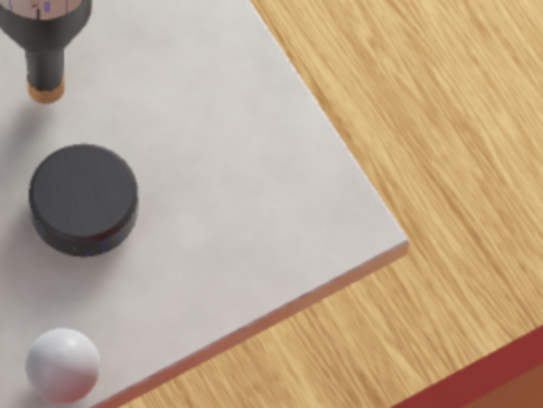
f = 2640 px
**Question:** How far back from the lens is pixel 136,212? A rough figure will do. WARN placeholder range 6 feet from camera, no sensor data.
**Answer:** 7 feet

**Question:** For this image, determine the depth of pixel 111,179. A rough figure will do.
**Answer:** 7 feet

